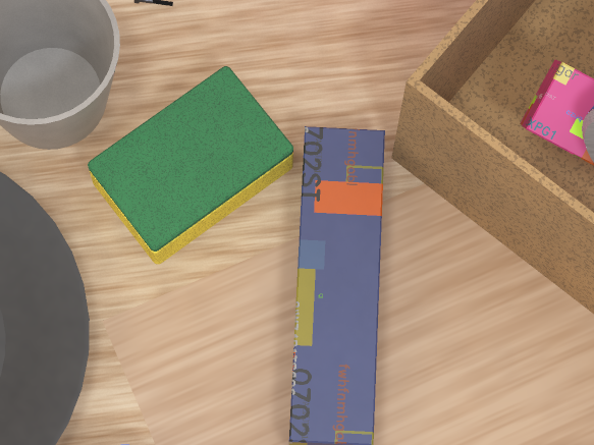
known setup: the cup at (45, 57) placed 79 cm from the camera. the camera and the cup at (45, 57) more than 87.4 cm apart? no
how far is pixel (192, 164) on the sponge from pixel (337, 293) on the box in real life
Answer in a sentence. The vector from pixel (337, 293) on the box to pixel (192, 164) on the sponge has a length of 8 cm.
